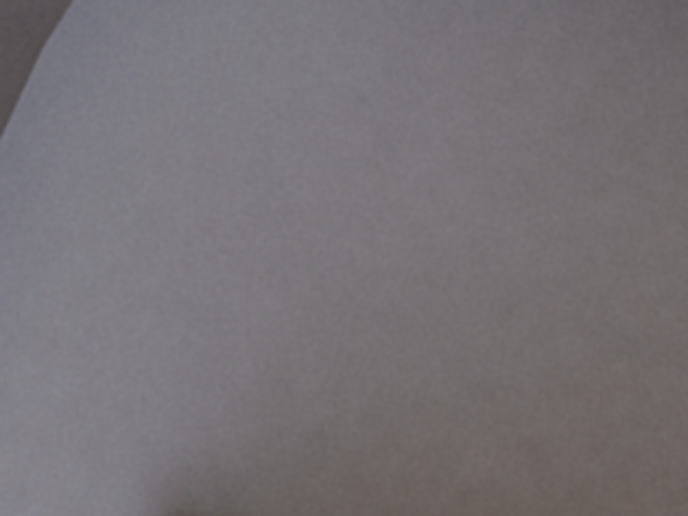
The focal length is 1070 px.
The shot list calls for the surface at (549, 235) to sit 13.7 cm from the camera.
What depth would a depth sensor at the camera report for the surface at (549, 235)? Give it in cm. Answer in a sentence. I'd estimate 14.4 cm.
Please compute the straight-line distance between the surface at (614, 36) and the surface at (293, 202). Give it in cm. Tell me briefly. ~4.9 cm
